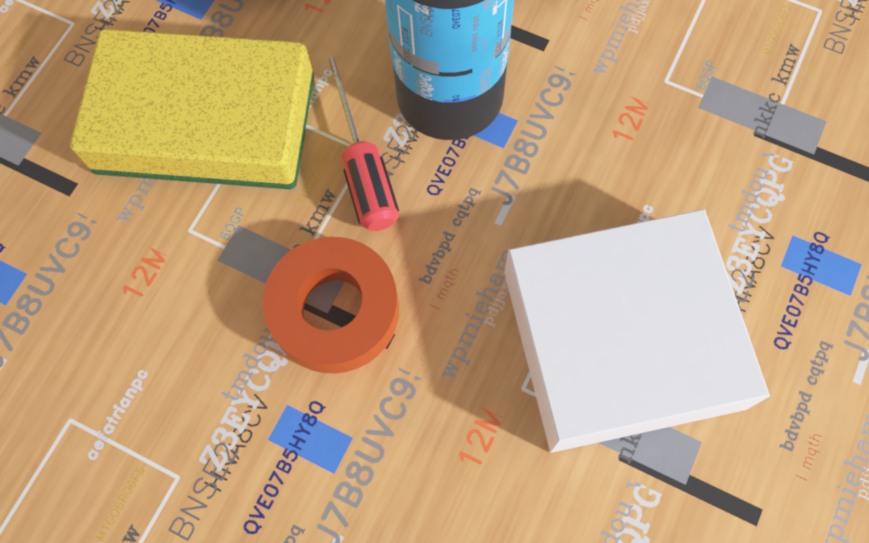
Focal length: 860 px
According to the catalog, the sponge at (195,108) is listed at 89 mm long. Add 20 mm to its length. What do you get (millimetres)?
That would be 109 mm.
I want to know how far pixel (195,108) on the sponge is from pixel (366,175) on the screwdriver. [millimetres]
I get 73 mm.
